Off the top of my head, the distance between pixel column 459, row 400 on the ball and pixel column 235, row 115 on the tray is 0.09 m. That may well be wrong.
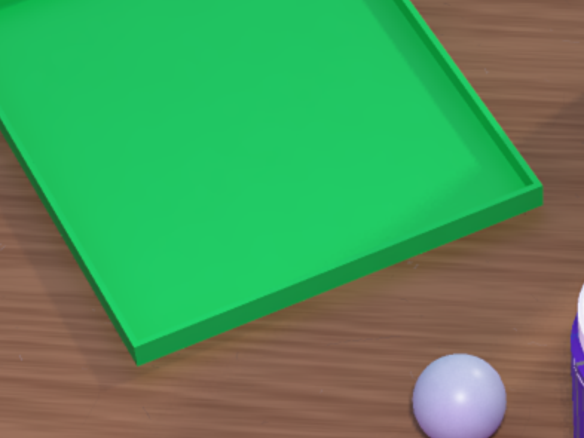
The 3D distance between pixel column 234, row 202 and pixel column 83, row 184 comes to 0.07 m.
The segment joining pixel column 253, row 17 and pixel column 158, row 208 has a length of 0.13 m.
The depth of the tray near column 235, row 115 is 1.67 m.
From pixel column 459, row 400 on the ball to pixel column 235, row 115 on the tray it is 0.23 m.
